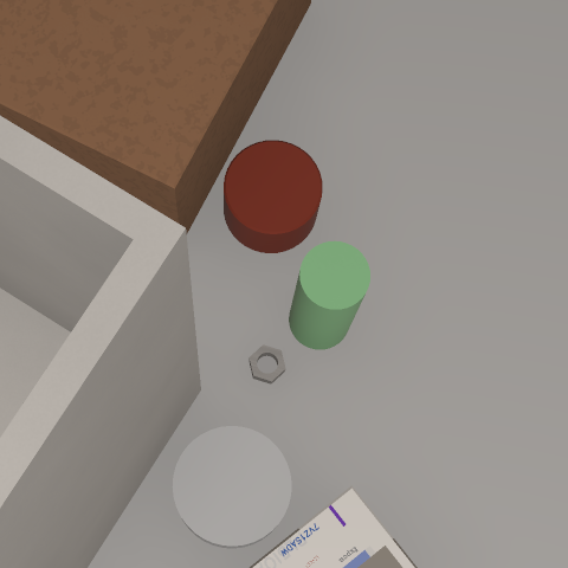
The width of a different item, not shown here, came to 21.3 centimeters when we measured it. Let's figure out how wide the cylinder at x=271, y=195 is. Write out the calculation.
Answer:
Distance ≈ 47.8 cm
Endpoints: (224, 196), (321, 196)
Span in the image = 321 − 224 = 97 px
Focal length ≈ 1250 px
Real span = distance × span in the image ÷ focal length = 47.8 × 97 ÷ 1250 = 3.7 cm
